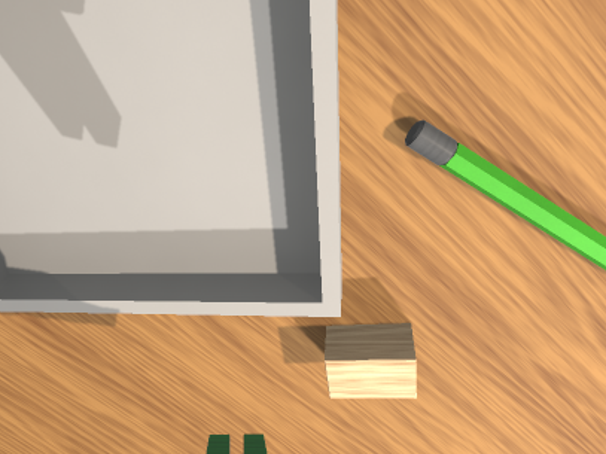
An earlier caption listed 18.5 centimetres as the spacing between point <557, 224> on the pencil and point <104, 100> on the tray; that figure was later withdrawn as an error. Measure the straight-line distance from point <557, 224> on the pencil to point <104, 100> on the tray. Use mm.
163 millimeters
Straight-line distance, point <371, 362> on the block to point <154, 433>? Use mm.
148 millimeters
